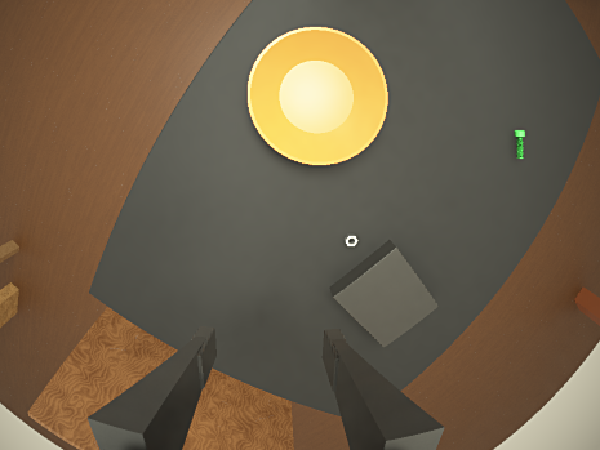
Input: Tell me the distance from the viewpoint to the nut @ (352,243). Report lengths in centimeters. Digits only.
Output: 33.4
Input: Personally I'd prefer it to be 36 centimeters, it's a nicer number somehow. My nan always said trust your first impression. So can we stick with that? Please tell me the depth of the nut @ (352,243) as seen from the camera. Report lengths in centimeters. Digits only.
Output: 33.4
